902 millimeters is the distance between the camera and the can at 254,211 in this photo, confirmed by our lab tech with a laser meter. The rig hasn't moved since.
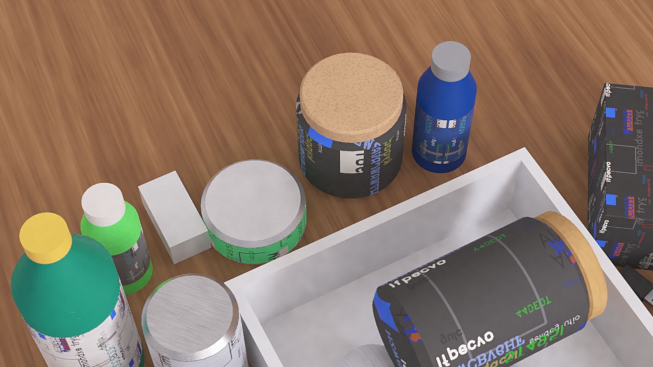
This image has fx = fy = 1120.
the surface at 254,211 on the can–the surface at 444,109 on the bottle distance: 172 millimeters
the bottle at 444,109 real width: 46 millimeters
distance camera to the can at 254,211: 902 millimeters
